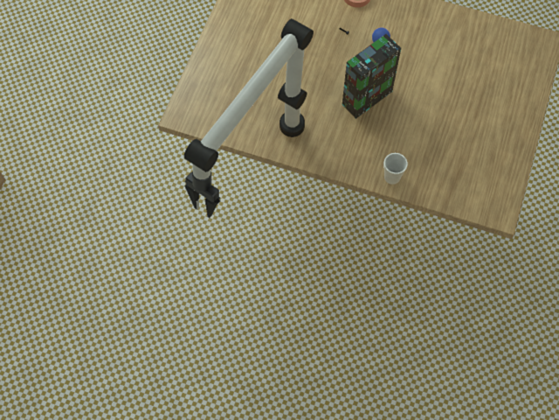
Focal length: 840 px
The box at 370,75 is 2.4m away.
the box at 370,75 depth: 2.4m
